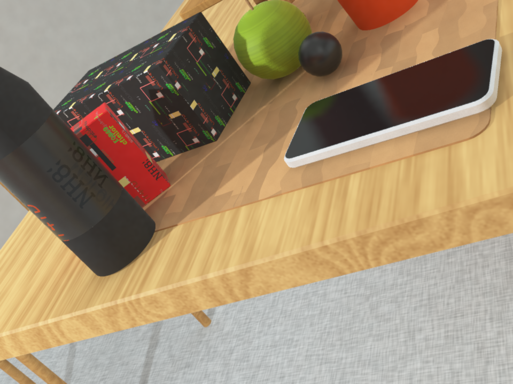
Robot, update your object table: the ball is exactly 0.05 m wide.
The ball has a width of 0.05 m.
